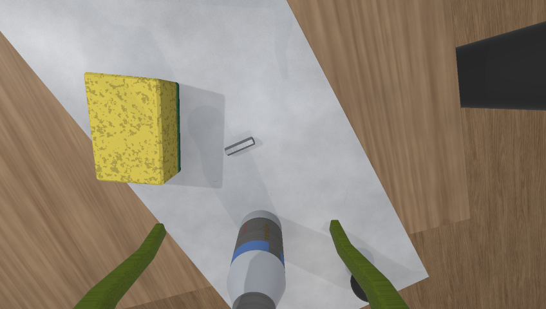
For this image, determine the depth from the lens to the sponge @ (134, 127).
171mm
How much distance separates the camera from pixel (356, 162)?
219mm
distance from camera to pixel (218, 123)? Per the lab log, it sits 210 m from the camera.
I think there's been a mix-up: it looks like 209mm, not 210 m.
